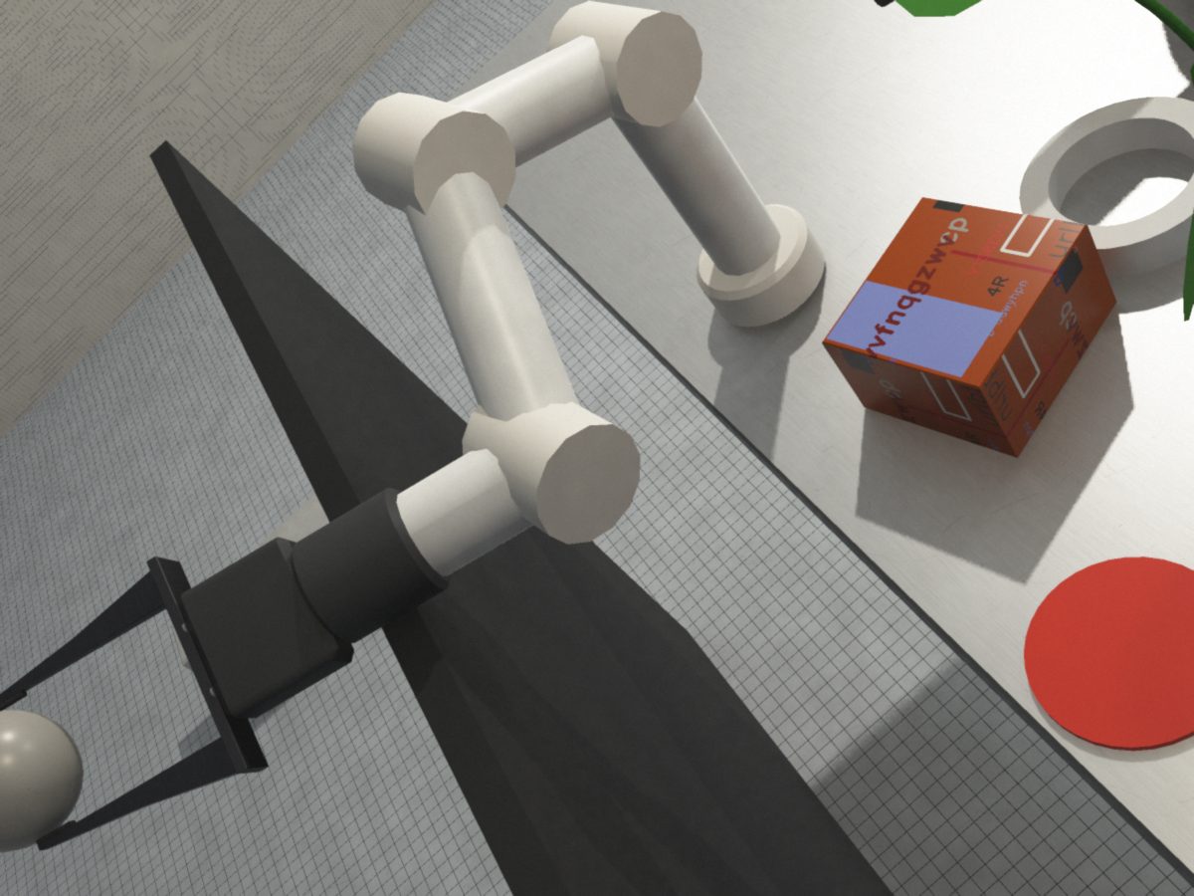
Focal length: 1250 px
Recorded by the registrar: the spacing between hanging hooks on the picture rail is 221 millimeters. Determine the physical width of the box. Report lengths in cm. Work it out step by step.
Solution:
Depth: about 65.4 cm
Edges: (882, 256), (1069, 376)
Size in the image = sqrt((1069 - 882)^2 + (376 - 256)^2) = 222 px
Real size = depth * size in the image / focal length = 65.4 * 222 / 1250 = 11.6 cm
